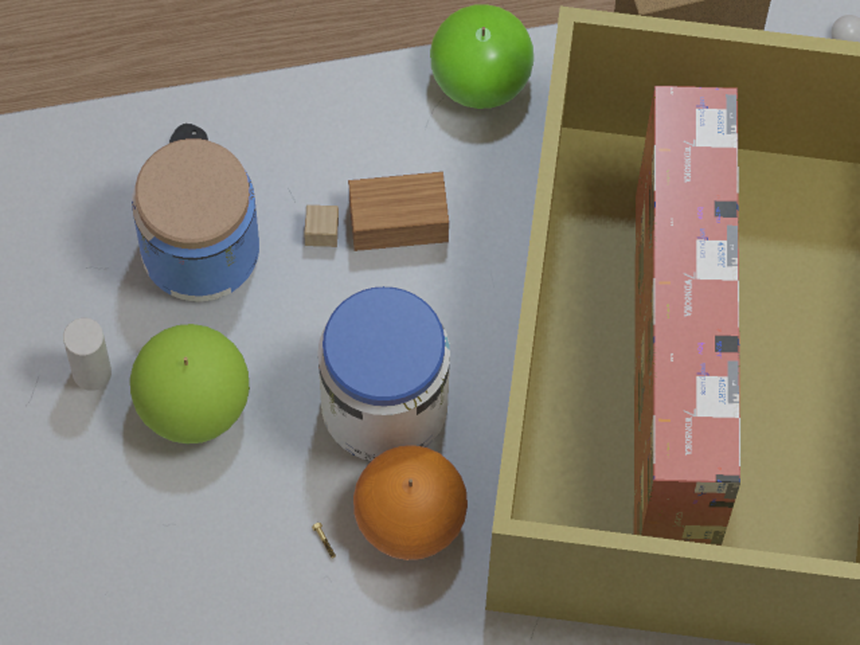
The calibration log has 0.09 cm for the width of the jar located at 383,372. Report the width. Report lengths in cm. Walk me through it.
0.09 cm can't be right, so I'll go by the picture.
Depth ≈ 213.7 cm
Edge pixels: (320, 373), (448, 373)
Apparent size = 448 - 320 = 128 px
Focal length ≈ 3180 px
True size = depth * apparent size / focal length = 213.7 * 128 / 3180 = 8.6 cm
